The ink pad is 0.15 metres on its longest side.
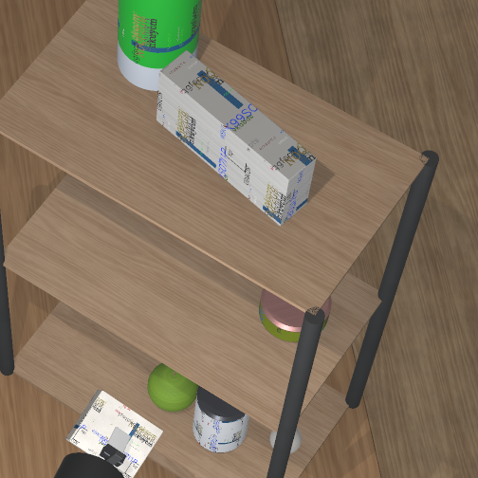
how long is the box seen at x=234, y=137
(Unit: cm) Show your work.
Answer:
Distance from the camera: about 179.2 cm
Endpoints: (159, 73), (307, 199)
Size in the image = sqrt((307 - 159)^2 + (199 - 73)^2) = 194 px
Focal length: about 1730 px
True size = distance from the camera * size in the image / focal length = 179.2 * 194 / 1730 = 20.1 cm
